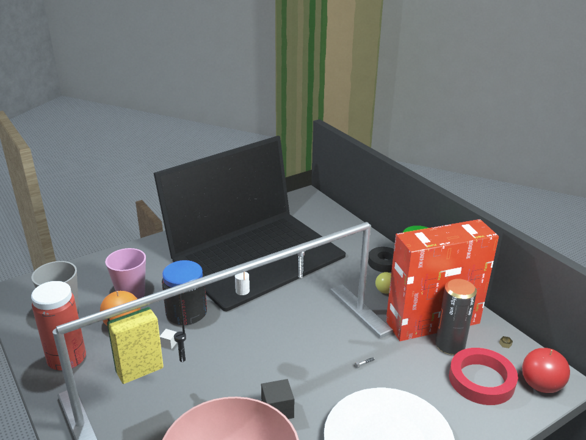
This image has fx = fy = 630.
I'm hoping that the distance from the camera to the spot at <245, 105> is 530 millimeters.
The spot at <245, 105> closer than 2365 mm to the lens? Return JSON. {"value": false}
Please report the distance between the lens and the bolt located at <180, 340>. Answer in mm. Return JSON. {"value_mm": 976}
